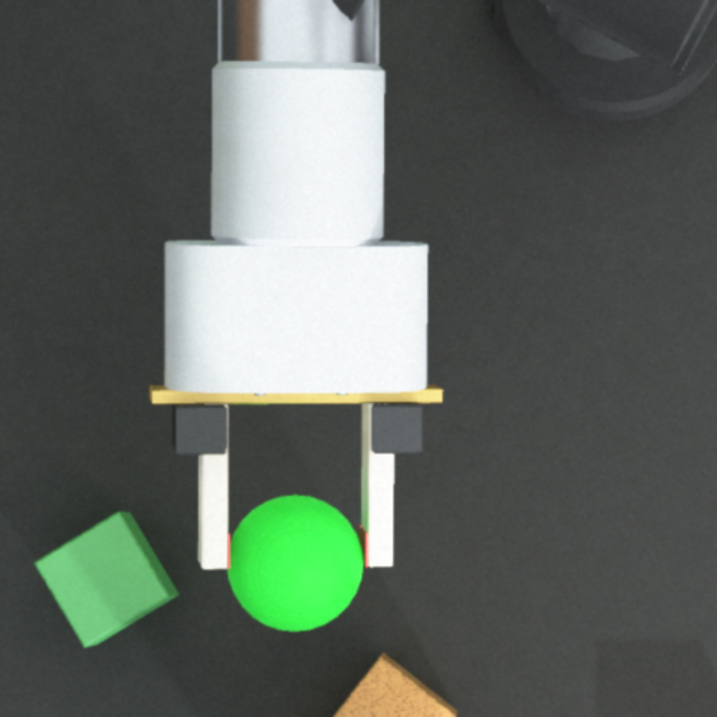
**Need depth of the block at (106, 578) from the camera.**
approx. 130 cm

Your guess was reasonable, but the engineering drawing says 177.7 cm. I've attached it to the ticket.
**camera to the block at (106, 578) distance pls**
177.7 cm

